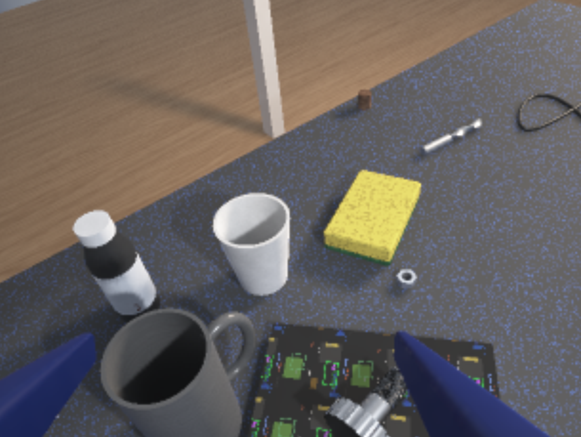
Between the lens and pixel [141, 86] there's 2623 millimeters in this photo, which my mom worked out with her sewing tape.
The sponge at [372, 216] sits 479 millimeters from the camera.
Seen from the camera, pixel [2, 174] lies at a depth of 2134 millimeters.
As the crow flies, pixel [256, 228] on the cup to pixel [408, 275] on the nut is 157 millimeters.
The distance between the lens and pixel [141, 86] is 2623 millimeters.
